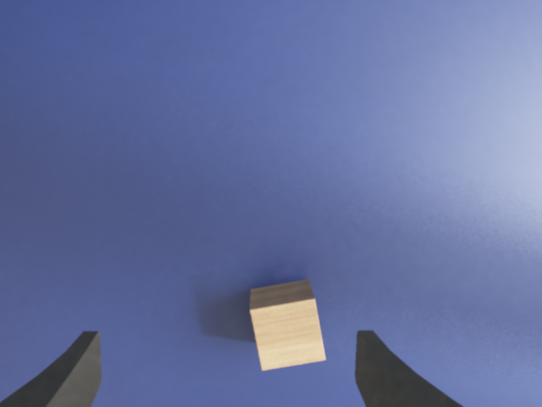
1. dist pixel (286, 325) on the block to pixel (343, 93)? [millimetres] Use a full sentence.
Measured point to point, pixel (286, 325) on the block and pixel (343, 93) are 120 mm apart.
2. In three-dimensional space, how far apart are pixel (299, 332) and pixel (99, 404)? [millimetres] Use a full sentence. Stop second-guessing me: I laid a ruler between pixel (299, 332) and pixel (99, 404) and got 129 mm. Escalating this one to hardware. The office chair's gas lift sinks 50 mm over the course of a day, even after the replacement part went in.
The straight-line distance between pixel (299, 332) and pixel (99, 404) is 129 mm.
